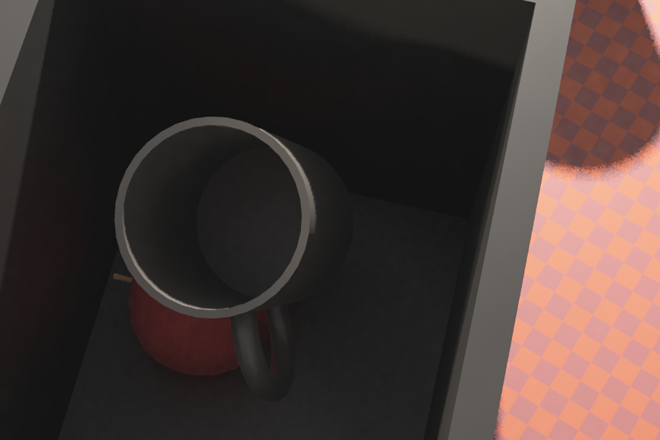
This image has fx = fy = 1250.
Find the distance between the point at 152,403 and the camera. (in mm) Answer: 613 millimeters
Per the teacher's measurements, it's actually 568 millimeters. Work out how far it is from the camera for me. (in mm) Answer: 568 millimeters
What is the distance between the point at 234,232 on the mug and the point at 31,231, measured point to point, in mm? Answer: 89 millimeters
